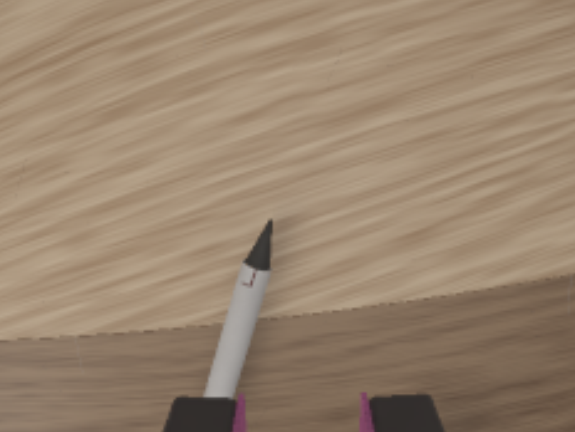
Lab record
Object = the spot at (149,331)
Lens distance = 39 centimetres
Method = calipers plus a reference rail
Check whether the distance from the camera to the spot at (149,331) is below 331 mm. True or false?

False.

